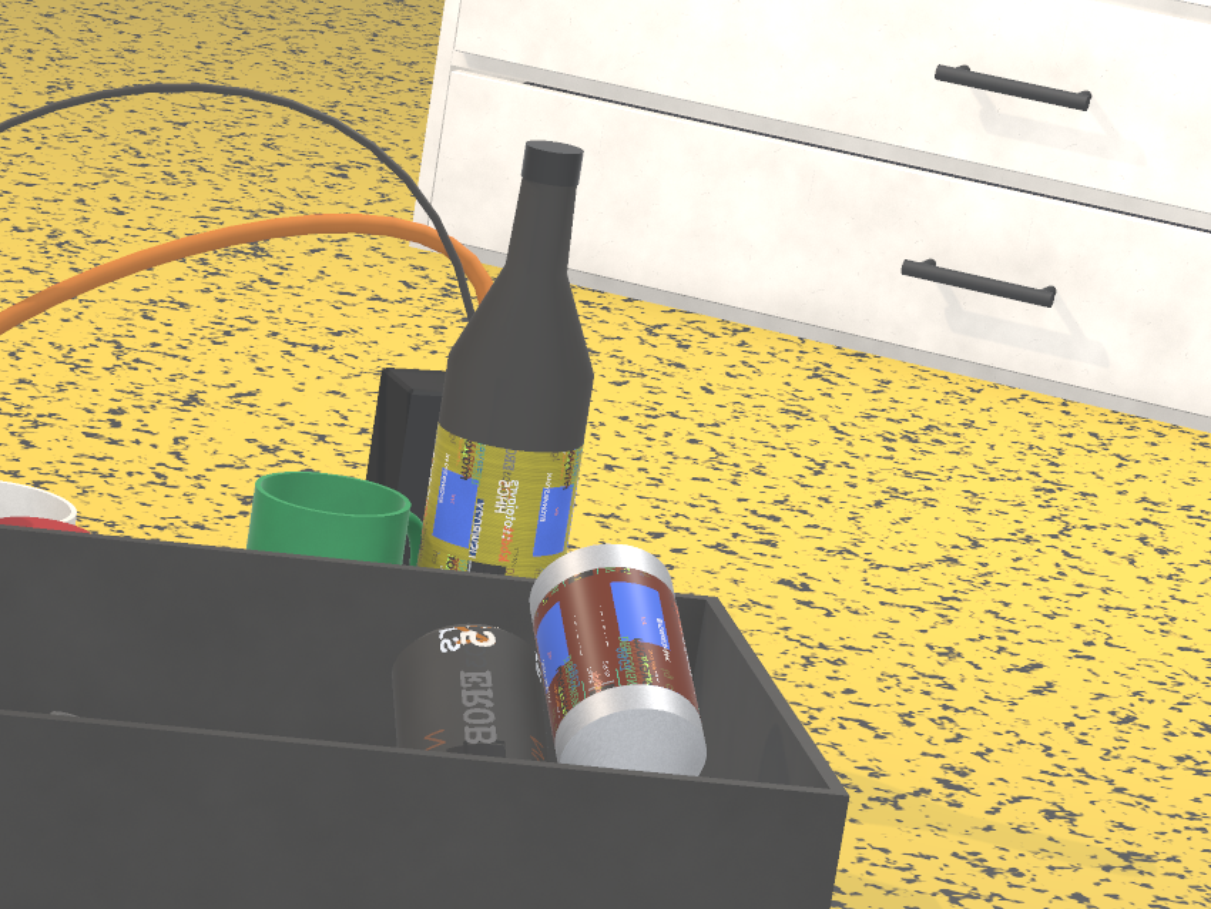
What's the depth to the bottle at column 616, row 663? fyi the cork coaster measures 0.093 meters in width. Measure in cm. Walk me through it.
Real span ≈ 6.5 cm
Opposite edges: (543, 679), (685, 653)
Span in the image = sqrt((685 - 543)^2 + (679 - 653)^2) = 144 px
Focal length ≈ 5190 px
Distance from the camera = focal length * real span / span in the image = 5190 * 6.5 / 144 = 234.3 cm
